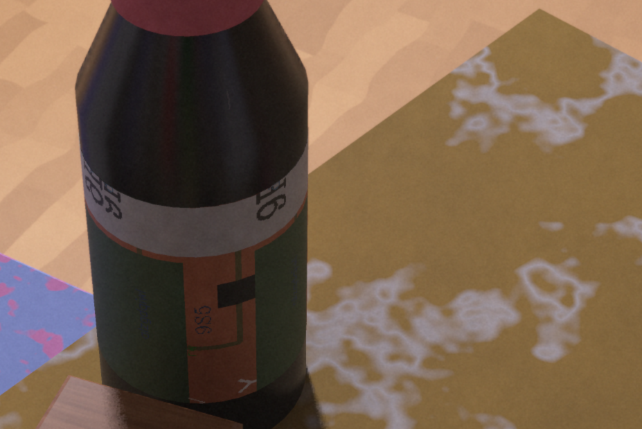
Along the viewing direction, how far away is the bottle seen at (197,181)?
390 millimeters.
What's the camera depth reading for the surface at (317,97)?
1989 millimeters.
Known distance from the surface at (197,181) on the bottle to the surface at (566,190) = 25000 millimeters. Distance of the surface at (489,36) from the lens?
2063 millimeters.
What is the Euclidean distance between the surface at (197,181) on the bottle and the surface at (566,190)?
Roughly 144 millimeters. The 25000 millimeters figure must have the wrong number or unit.
